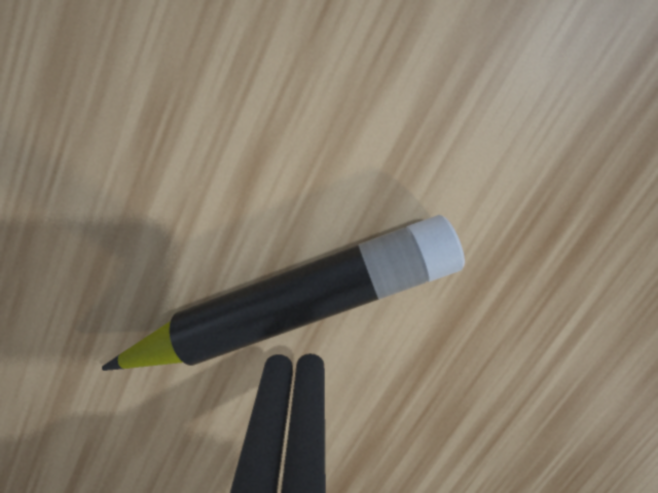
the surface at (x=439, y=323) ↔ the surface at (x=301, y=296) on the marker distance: 2 inches
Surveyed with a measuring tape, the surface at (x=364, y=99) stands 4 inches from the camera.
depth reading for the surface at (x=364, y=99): 4 inches
